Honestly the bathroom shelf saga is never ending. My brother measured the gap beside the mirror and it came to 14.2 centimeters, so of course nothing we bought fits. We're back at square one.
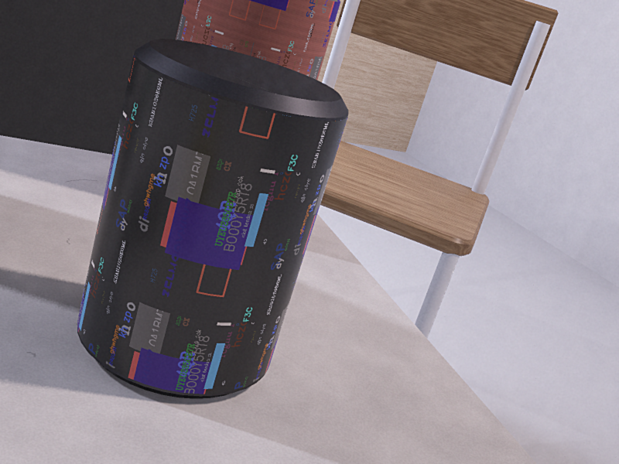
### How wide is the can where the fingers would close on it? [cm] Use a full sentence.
The can measures 7 centimeters across.

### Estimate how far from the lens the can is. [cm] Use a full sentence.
Measured from the camera, the can is 22.9 centimeters away.

